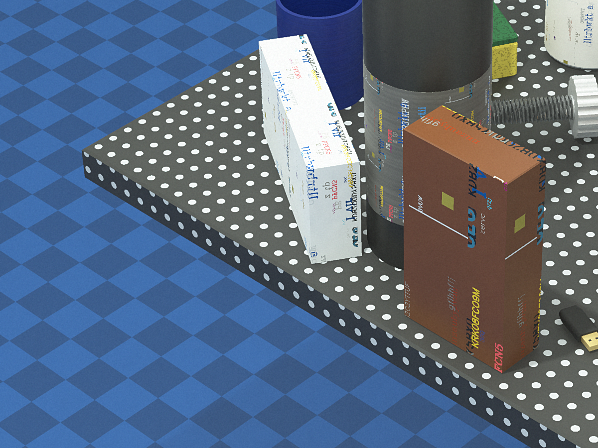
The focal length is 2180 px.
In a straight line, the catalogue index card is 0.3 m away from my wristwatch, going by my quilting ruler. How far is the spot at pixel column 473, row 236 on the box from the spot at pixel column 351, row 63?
about 0.32 m
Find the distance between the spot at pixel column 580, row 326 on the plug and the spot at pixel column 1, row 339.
about 1.17 m
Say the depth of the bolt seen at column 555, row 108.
about 1.66 m
